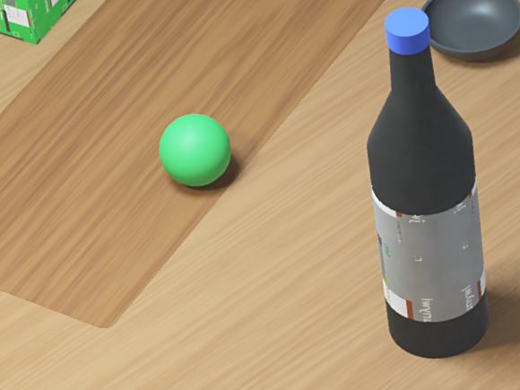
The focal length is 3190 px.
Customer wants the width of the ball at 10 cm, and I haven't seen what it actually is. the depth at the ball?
250 cm
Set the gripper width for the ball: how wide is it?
6 cm
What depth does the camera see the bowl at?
266 cm
